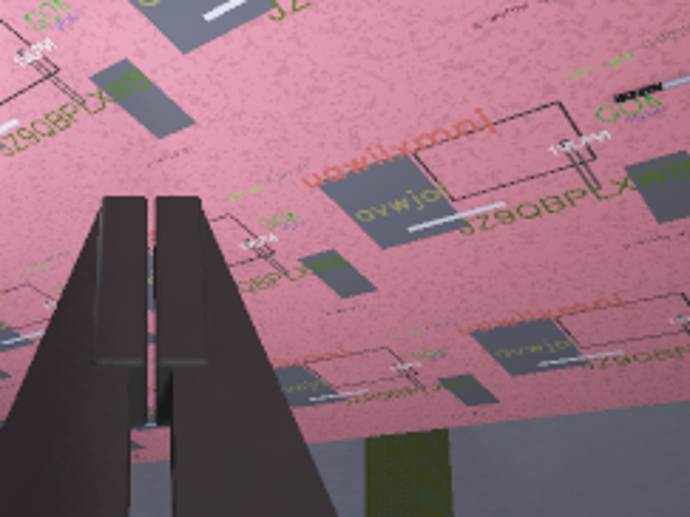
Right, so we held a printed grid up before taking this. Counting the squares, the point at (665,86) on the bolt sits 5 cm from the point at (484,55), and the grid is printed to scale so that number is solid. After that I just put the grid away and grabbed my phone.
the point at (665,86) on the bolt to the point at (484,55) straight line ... 5 cm
